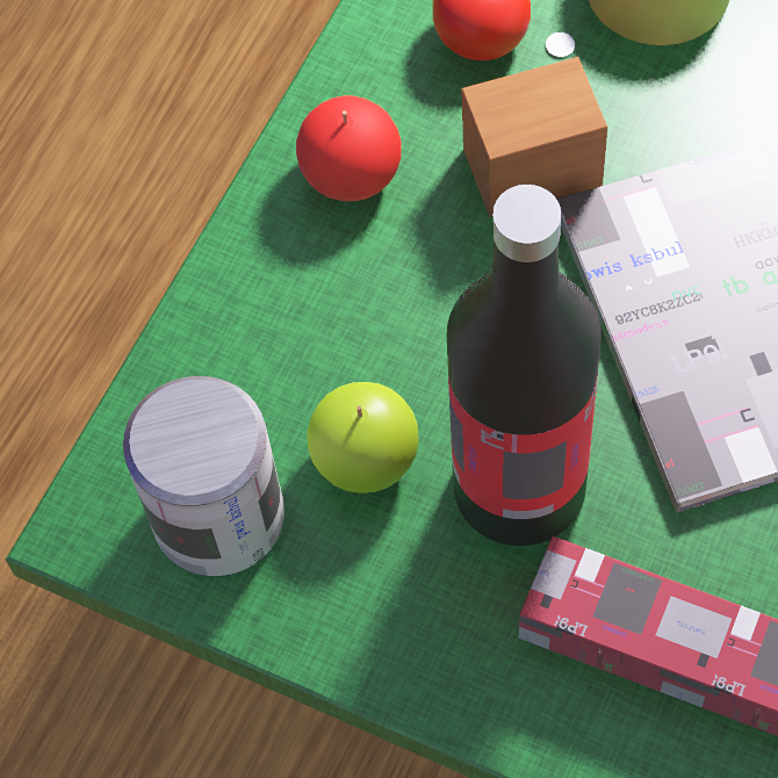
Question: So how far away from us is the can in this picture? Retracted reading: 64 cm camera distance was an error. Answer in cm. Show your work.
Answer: Actual size ≈ 7.2 cm
Edge pixels: (142, 501), (271, 449)
Size in pixels = √((271 - 142)² + (501 - 449)²) = 139 px
Focal length ≈ 2080 px
Depth = focal length × actual size / size in pixels = 2080 × 7.2 / 139 = 107.7 cm
